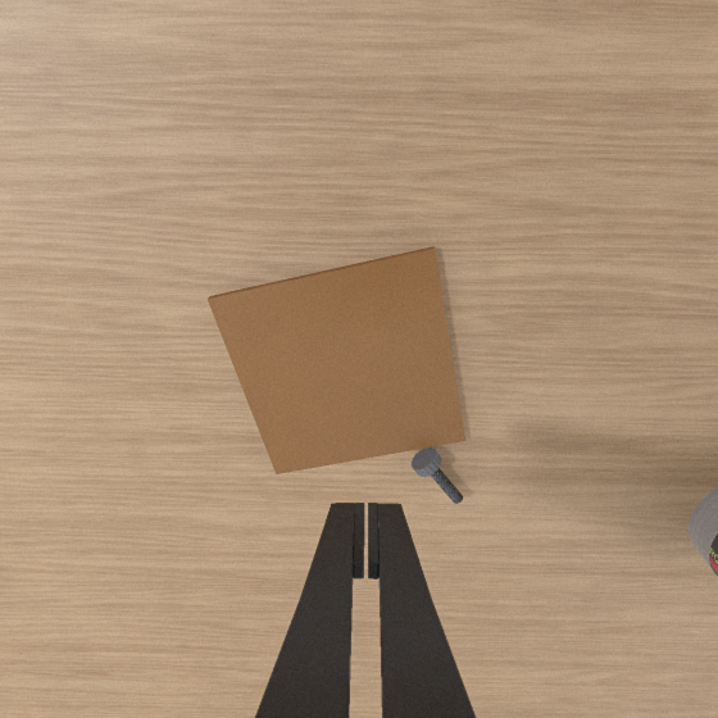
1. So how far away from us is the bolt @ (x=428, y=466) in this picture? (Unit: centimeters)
19.4 centimetres.
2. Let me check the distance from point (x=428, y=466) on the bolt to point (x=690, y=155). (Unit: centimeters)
13.7 centimetres.
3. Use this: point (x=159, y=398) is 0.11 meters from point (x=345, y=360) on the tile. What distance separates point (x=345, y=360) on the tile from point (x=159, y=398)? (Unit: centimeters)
11 centimetres.
